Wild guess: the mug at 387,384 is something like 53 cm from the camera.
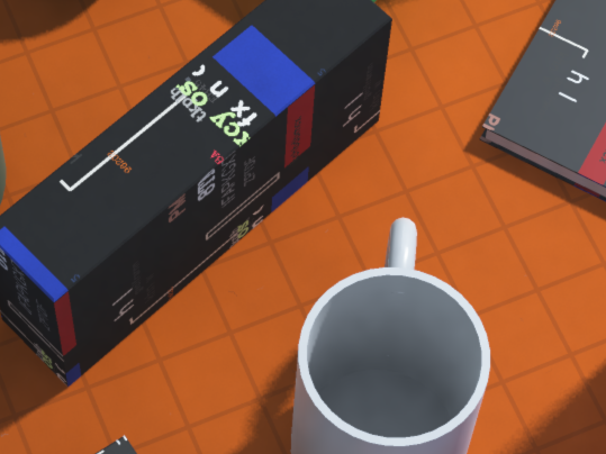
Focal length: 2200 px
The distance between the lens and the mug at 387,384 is 88 cm.
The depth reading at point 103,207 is 81 cm.
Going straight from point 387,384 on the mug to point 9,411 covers 15 cm.
